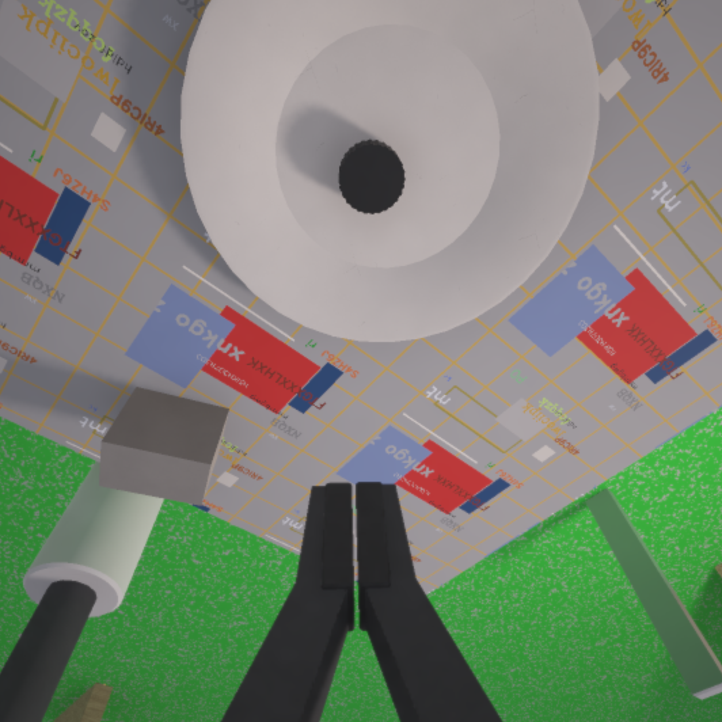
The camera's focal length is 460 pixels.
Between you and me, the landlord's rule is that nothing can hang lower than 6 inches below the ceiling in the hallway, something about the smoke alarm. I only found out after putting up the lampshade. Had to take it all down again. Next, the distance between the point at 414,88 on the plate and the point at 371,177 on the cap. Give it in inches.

I get 1.9 inches.

